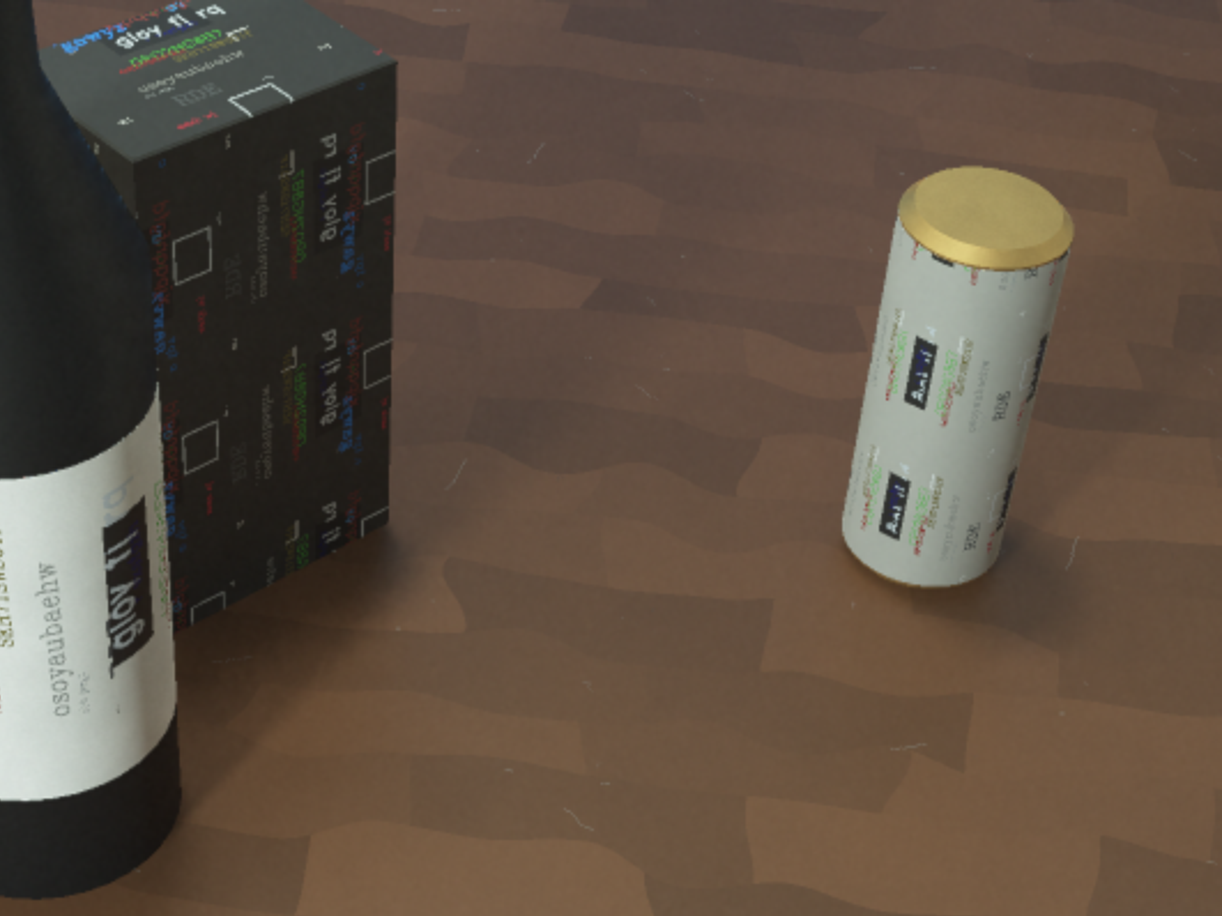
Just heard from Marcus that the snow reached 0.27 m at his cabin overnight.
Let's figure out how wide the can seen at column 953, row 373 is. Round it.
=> 0.05 m.
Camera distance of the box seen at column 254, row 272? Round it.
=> 0.7 m.
